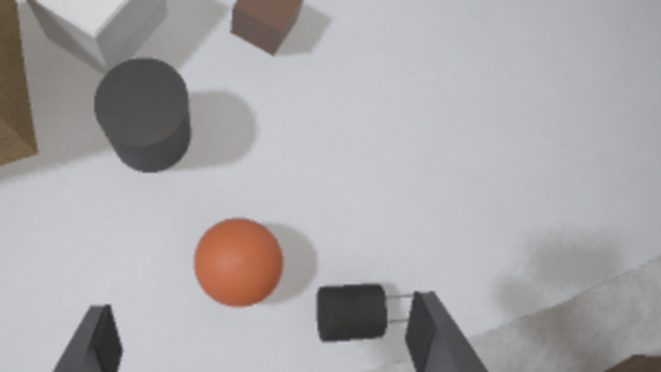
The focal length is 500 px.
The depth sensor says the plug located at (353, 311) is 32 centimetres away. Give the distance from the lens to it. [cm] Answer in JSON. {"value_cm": 32}
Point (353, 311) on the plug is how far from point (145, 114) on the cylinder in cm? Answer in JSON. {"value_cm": 18}
